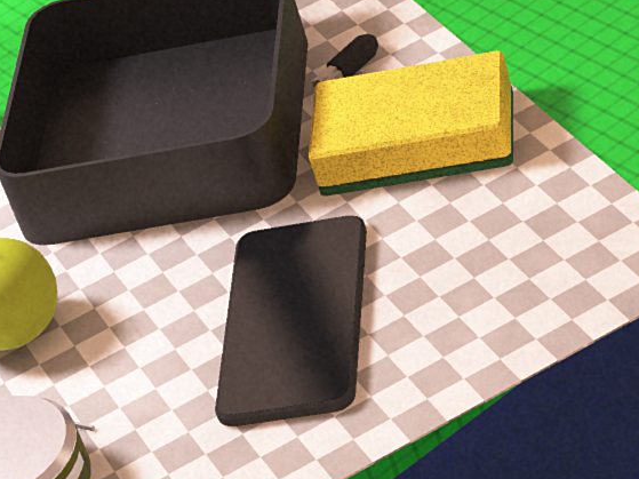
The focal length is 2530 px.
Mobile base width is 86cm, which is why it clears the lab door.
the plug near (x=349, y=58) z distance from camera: 153cm
